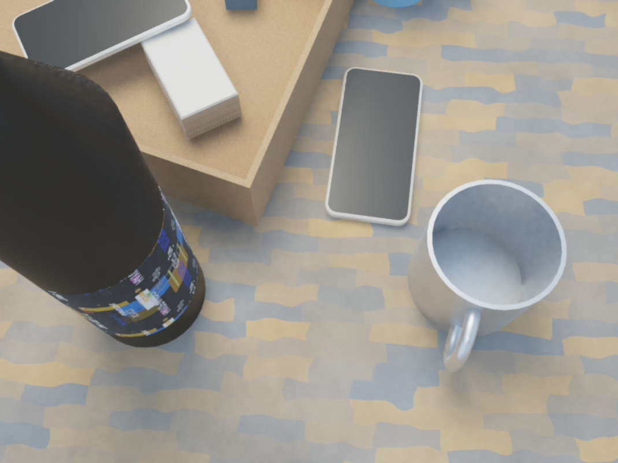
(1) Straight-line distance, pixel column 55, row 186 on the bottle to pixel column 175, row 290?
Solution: Close to 16.8 cm.
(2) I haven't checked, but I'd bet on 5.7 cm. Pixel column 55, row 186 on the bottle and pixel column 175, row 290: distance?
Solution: Close to 16.8 cm.
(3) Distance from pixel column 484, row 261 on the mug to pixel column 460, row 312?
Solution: Just about 8.5 cm.
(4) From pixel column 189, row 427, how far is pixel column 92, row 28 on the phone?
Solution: I get 33.2 cm.
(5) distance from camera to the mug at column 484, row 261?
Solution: Approximately 49.8 cm.
